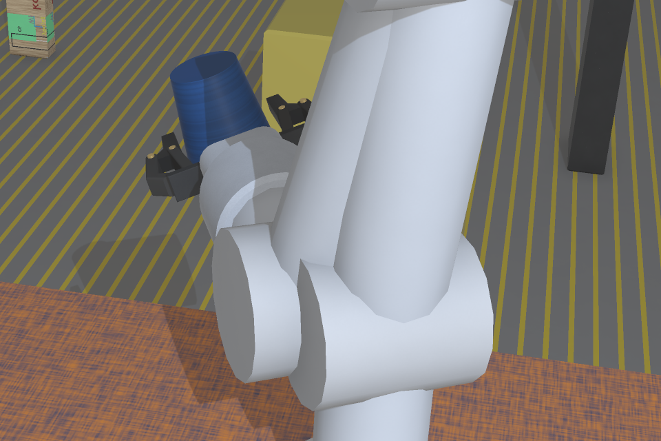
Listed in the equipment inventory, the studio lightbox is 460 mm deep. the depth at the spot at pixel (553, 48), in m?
3.161 metres.
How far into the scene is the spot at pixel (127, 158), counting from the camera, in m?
2.52 metres.
